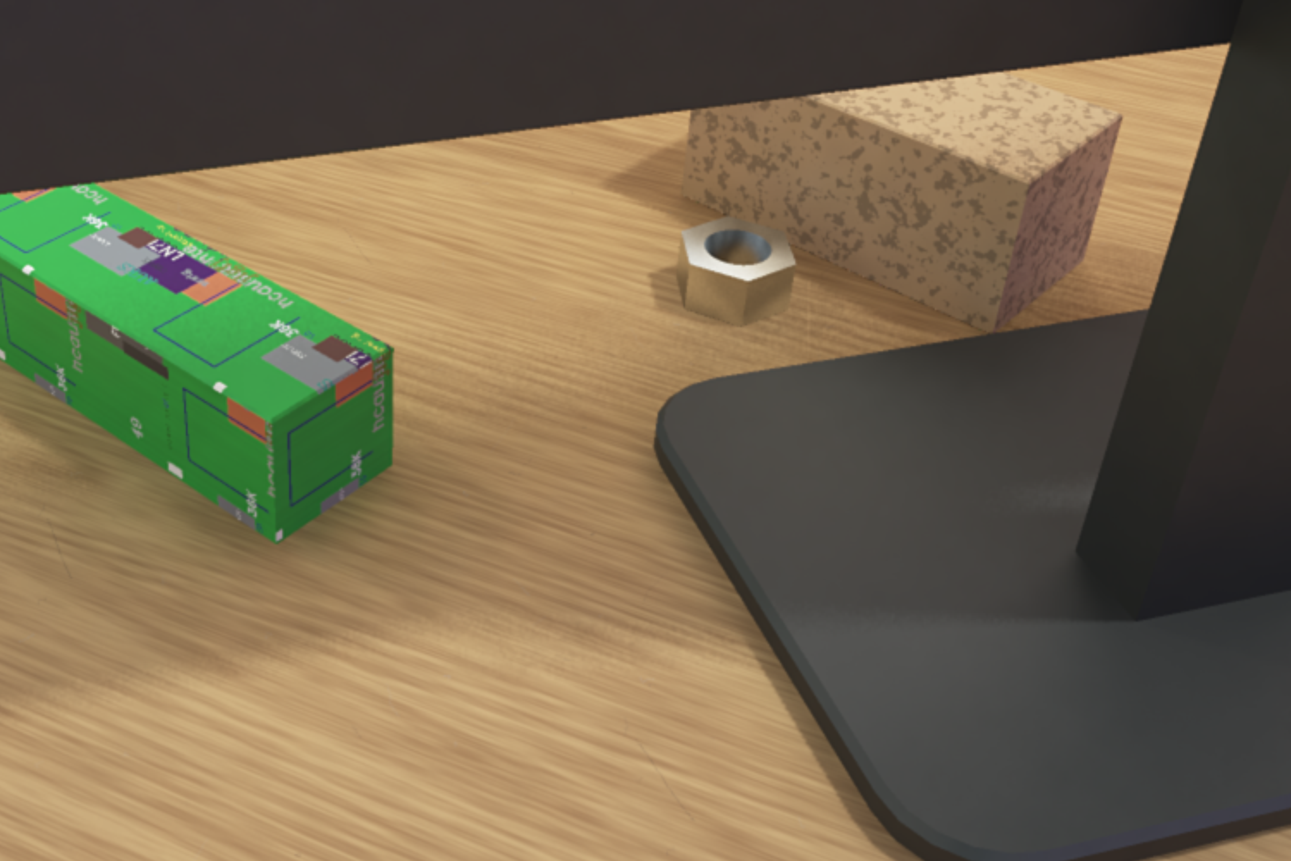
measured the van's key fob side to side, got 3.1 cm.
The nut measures 3.5 cm across.
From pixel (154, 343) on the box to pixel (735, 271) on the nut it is 18.1 cm.
